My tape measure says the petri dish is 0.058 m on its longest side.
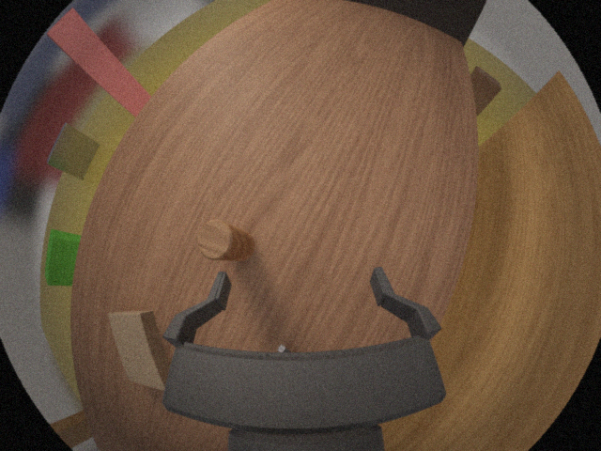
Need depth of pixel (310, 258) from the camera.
Roughly 0.176 m.
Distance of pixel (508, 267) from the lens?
Roughly 0.278 m.
